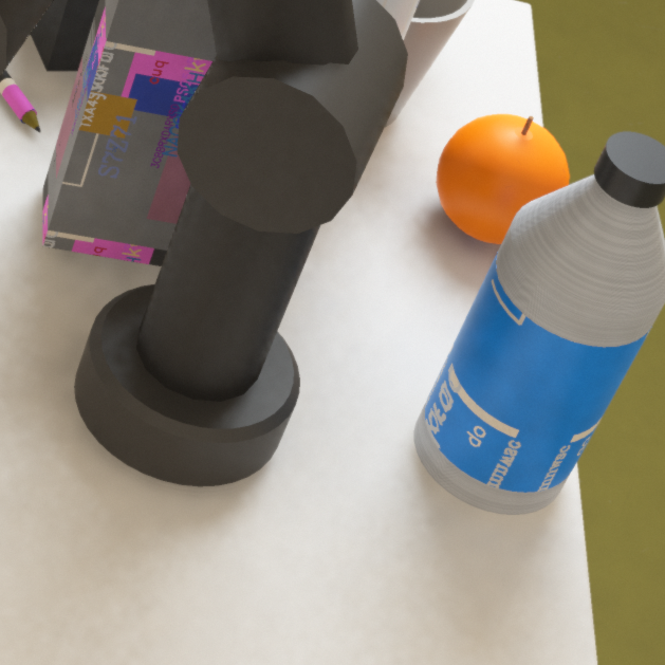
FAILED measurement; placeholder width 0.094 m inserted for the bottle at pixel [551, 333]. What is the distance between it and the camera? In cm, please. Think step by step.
Physical size ≈ 6.8 cm
Edges: (483, 282), (633, 357)
Size in the image = √((633 − 483)² + (357 − 282)²) = 168 px
Focal length ≈ 2480 px
Distance from the camera = focal length × physical size / size in the image = 2480 × 6.8 / 168 = 100.4 cm
